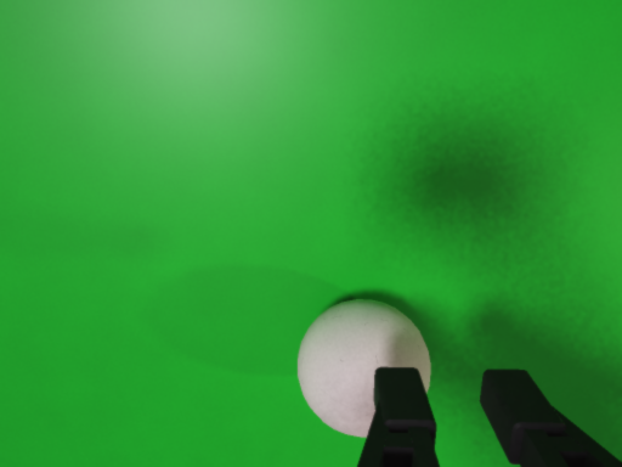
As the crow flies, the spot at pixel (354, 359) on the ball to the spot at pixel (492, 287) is 0.06 metres.
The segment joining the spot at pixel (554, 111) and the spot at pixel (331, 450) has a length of 0.14 metres.
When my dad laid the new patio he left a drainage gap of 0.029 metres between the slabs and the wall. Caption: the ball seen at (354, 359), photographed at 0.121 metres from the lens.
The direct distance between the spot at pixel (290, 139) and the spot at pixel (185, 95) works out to 0.034 metres.
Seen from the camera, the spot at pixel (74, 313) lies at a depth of 0.158 metres.
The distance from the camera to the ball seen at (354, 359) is 0.121 metres.
